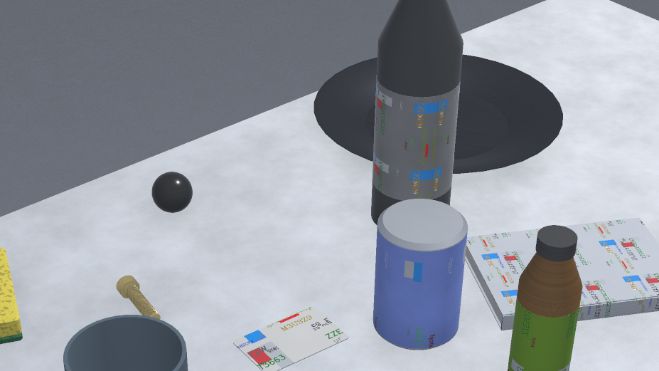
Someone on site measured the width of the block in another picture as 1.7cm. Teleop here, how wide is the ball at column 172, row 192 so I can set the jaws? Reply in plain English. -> roughly 3.8cm
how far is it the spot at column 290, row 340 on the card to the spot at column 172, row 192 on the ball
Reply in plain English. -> Approximately 22.1cm.
